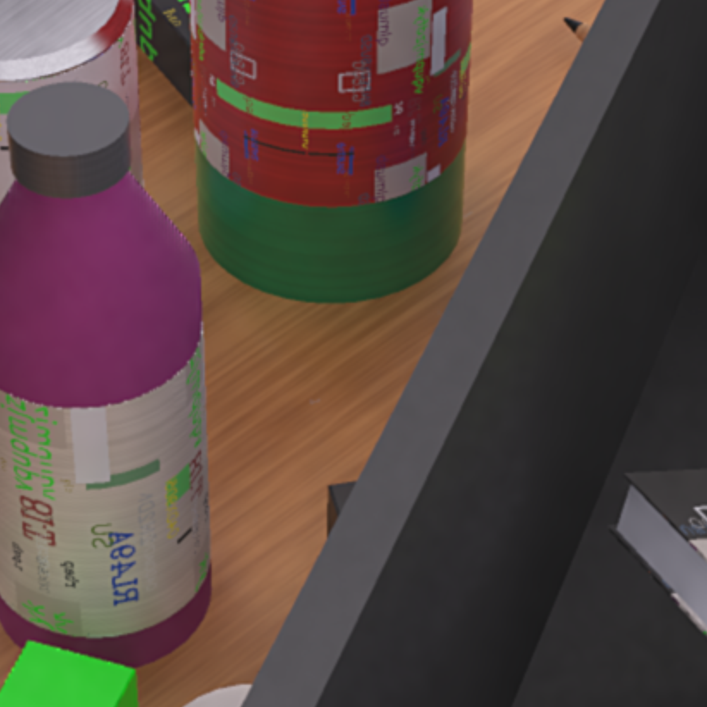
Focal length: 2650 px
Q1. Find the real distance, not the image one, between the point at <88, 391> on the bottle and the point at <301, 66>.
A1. roughly 16.4 cm

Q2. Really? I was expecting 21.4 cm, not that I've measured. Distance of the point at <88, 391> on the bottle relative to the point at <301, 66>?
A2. roughly 16.4 cm

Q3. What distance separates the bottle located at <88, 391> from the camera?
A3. roughly 66.1 cm

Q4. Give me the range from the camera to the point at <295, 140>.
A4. roughly 80.5 cm

